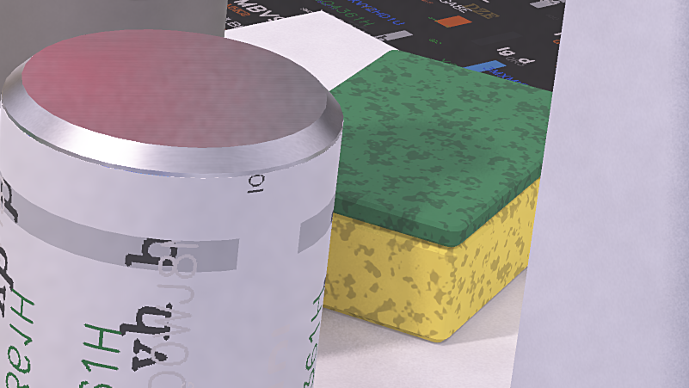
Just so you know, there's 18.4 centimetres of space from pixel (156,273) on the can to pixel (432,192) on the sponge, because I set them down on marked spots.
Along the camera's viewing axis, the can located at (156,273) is 59.6 centimetres out.
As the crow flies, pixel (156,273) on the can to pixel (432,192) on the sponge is 18.4 centimetres.
